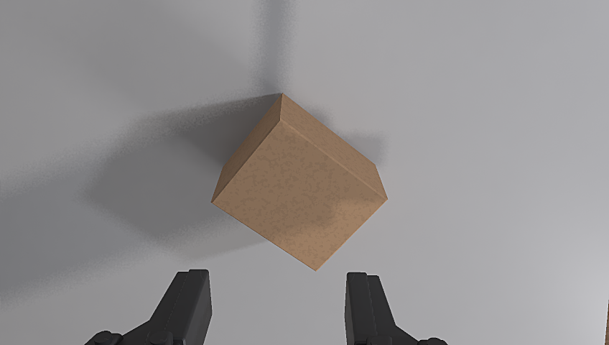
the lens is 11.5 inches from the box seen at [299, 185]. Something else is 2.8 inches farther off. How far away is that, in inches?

14.3 inches.

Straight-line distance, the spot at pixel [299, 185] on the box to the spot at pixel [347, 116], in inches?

2.8 inches.

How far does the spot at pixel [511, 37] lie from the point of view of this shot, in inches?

12.2 inches.

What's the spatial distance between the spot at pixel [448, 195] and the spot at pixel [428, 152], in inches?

1.6 inches.

